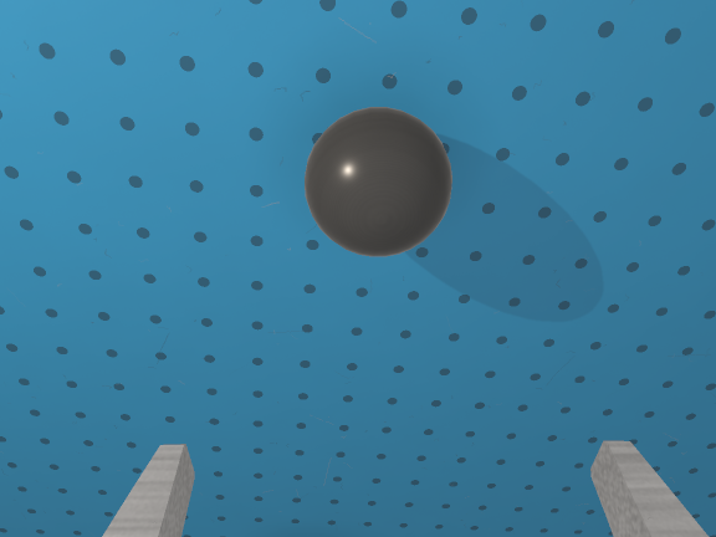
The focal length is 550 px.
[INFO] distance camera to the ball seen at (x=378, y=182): 22 centimetres
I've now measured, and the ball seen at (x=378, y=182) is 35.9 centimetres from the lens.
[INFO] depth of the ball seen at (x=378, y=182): 35.9 centimetres
